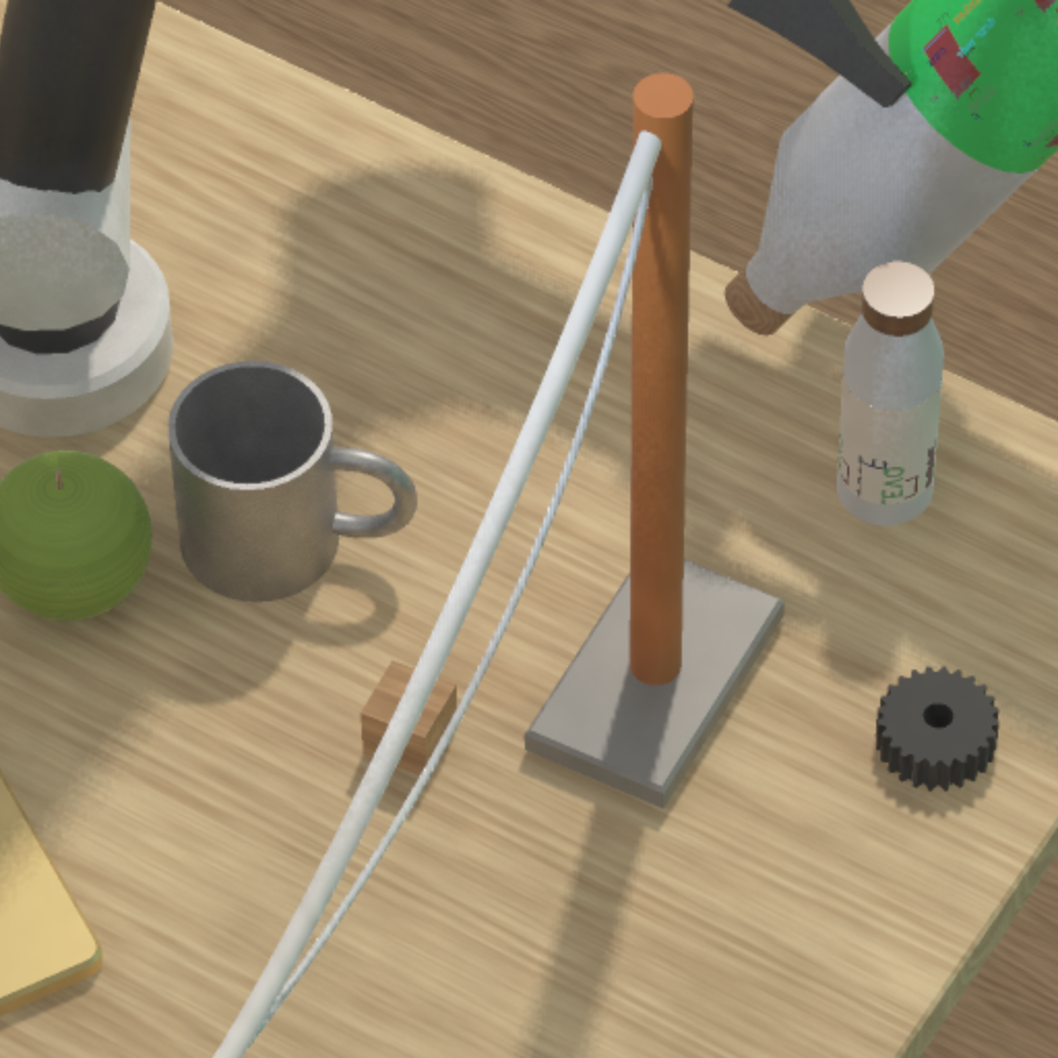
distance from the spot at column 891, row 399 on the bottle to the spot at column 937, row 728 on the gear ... 0.14 m.
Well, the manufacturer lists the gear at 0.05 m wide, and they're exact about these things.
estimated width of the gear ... 0.05 m.
